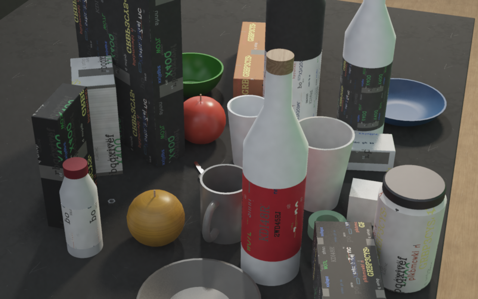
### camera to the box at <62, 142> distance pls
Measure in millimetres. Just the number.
966

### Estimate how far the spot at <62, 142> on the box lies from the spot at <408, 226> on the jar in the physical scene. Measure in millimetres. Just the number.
440

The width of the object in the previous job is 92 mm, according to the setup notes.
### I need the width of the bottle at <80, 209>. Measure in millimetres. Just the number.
46

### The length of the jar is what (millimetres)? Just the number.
158

